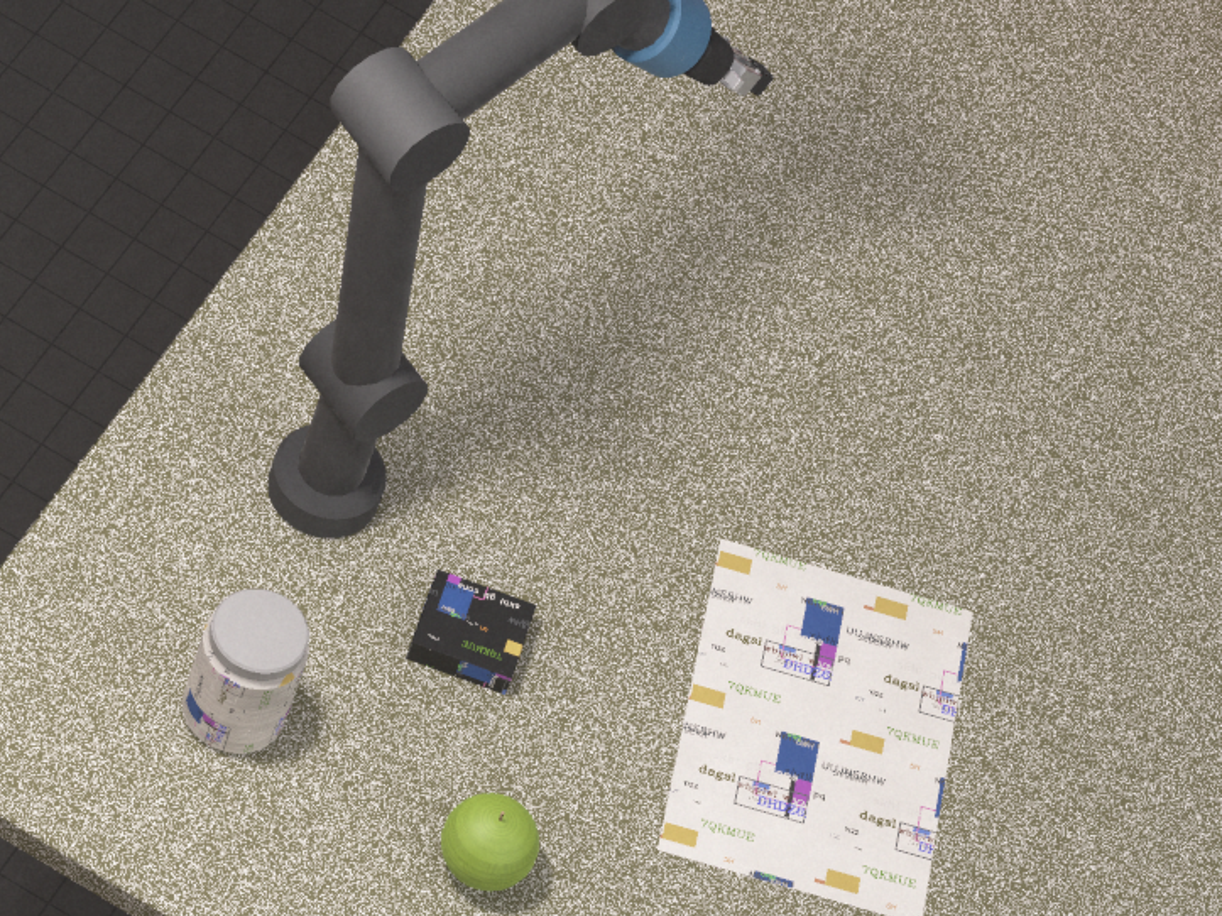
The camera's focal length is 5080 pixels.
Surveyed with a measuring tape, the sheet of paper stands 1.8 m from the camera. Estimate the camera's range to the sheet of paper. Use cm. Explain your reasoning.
Depth = 180.0 cm (given)
There's nothing to calculate: the depth is 180.0 cm.
